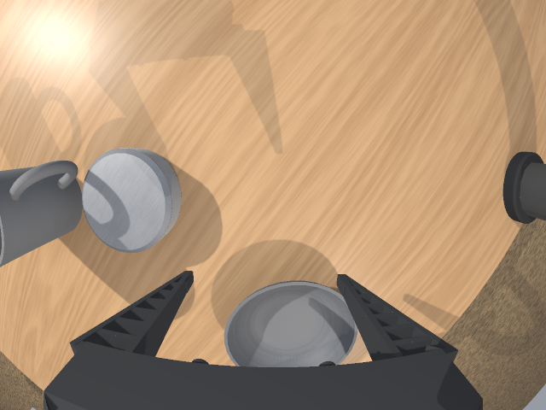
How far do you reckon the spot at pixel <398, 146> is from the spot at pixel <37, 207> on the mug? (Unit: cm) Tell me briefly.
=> Around 31.1 cm.
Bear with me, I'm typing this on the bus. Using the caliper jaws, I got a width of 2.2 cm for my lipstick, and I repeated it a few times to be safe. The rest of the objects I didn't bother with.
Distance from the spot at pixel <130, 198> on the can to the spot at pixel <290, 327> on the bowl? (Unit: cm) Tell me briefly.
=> ~18.8 cm
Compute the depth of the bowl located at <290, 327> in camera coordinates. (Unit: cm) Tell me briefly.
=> I'd say 24.9 cm.
